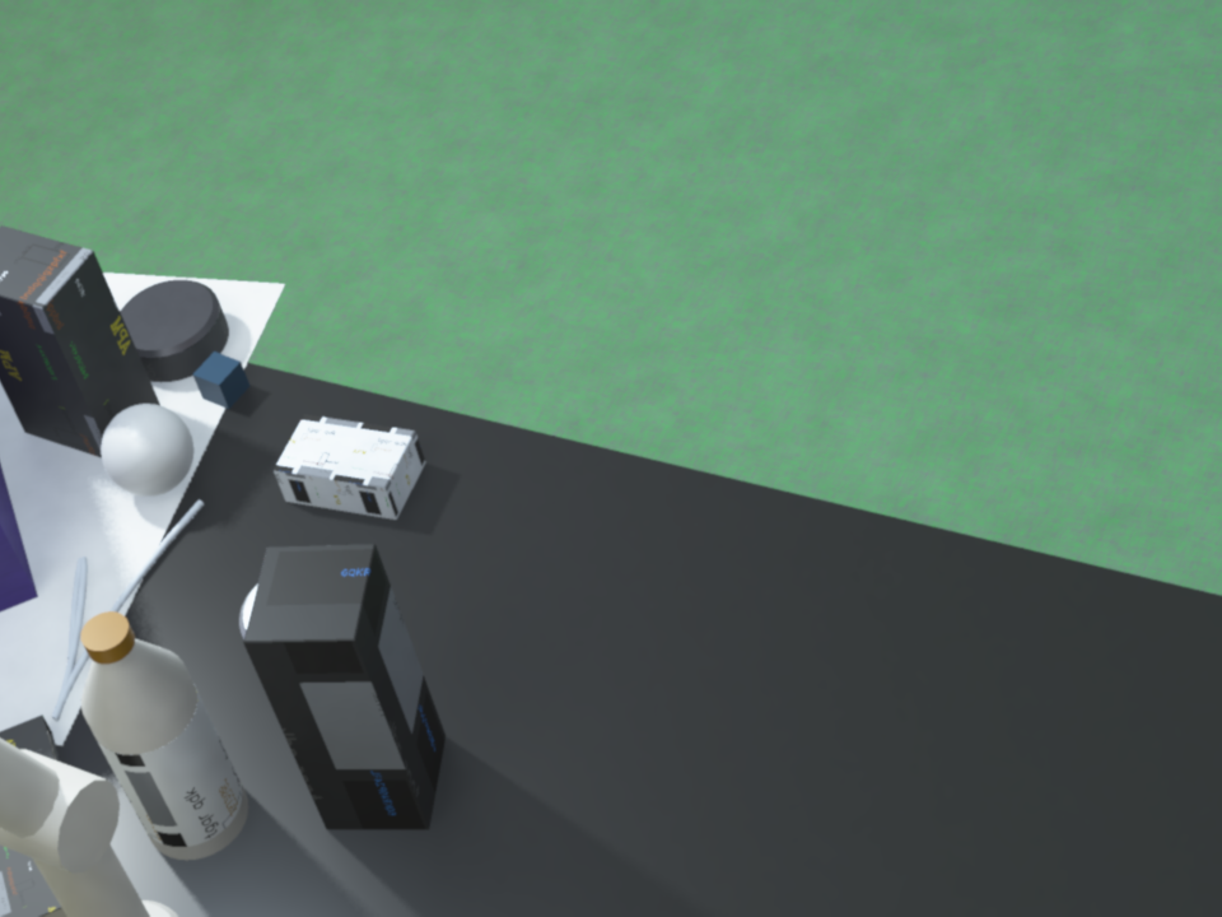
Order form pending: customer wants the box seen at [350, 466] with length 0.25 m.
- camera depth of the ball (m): 1.79
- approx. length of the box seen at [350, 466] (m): 0.1
